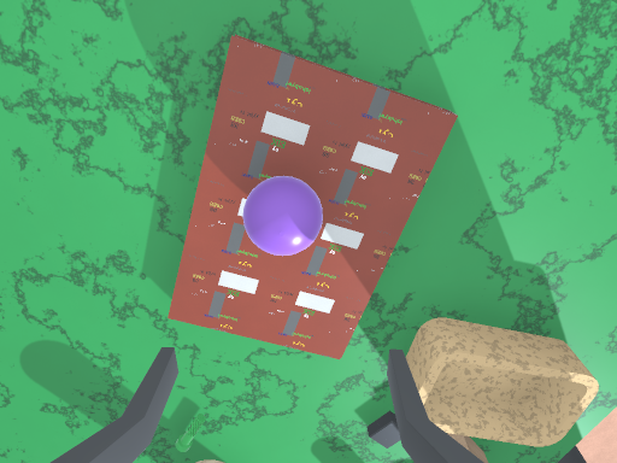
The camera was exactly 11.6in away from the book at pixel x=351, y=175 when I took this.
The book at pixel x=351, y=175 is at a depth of 11.6in.
